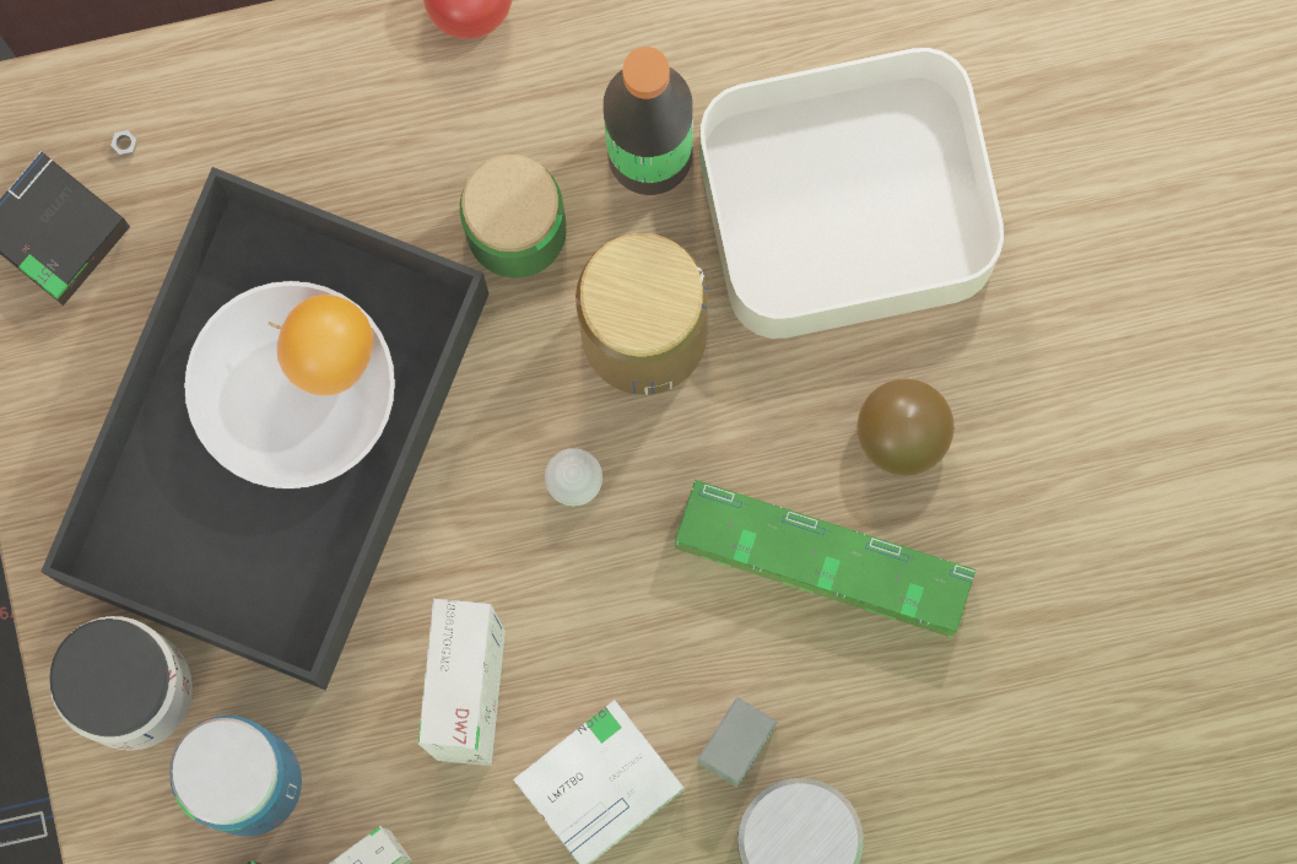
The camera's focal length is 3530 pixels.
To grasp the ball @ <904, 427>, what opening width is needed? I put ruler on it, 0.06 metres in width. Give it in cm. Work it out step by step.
True size ≈ 6.0 cm (from the question)
No estimate is needed, so the answer is 6.0 cm.
